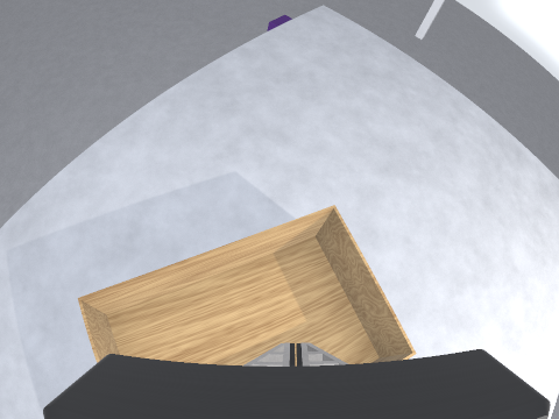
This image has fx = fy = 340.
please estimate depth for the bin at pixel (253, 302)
around 41.6 centimetres
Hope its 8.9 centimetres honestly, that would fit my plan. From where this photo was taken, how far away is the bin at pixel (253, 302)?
around 41.6 centimetres
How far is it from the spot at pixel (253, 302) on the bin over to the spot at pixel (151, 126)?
around 32.4 centimetres
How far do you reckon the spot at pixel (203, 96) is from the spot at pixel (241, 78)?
around 8.6 centimetres
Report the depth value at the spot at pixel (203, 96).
around 56.4 centimetres
